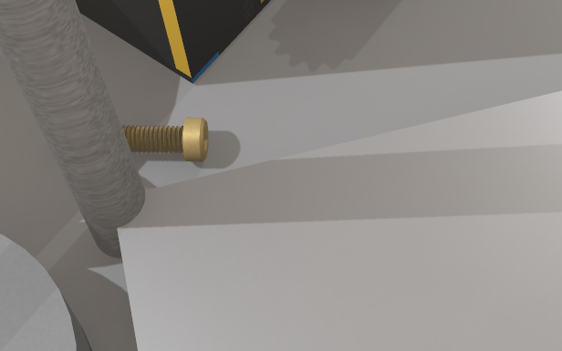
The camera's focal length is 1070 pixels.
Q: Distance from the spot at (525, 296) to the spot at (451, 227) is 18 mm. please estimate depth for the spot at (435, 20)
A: 236 mm
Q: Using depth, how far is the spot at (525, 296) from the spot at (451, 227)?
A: 18 mm
